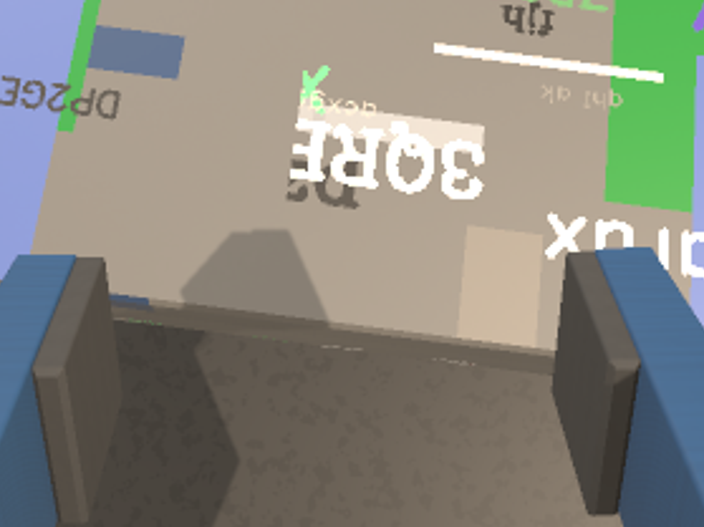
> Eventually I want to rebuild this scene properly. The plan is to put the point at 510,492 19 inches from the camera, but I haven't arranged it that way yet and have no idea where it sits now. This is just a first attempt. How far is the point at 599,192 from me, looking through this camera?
approx. 5.7 inches
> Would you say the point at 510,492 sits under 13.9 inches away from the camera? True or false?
true
